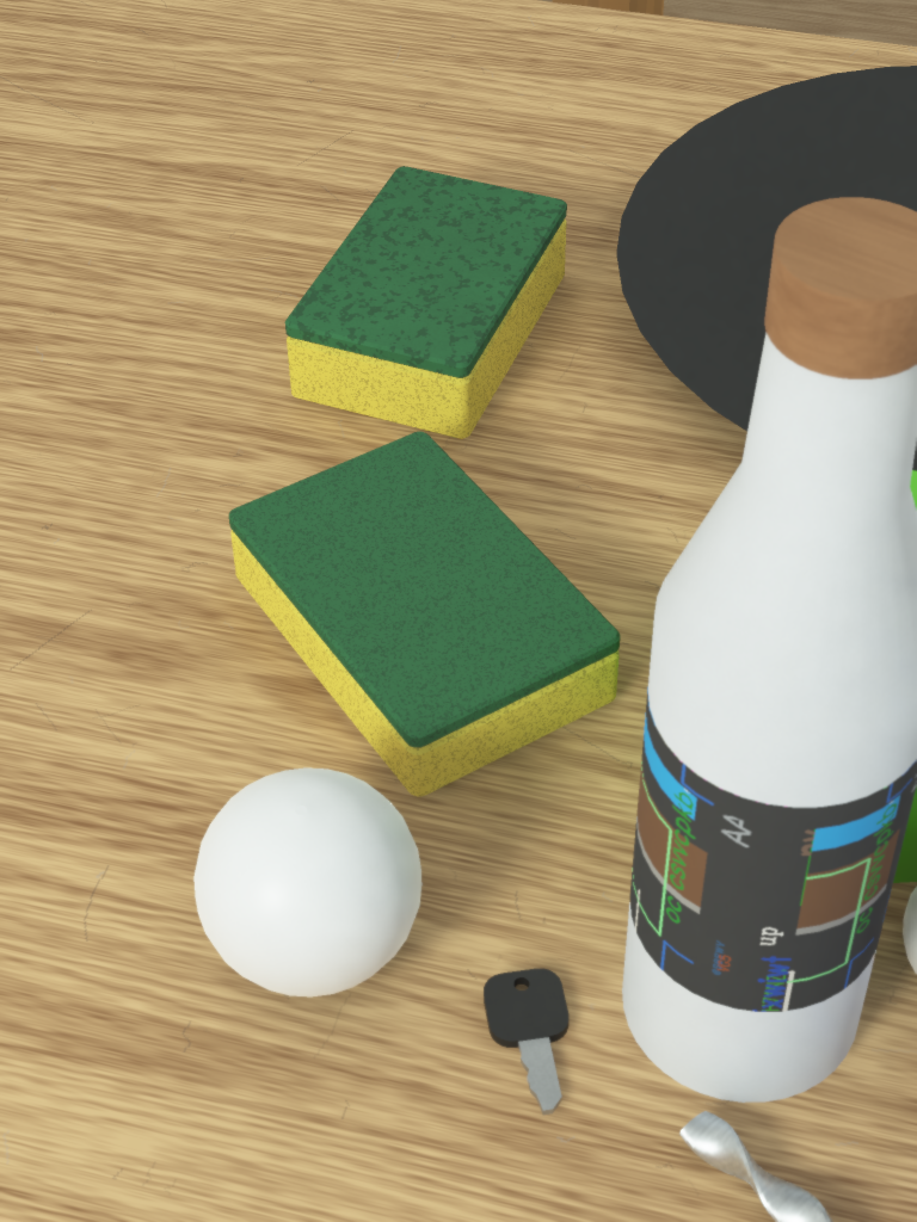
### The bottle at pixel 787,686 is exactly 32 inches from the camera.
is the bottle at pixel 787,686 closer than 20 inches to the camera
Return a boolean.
False

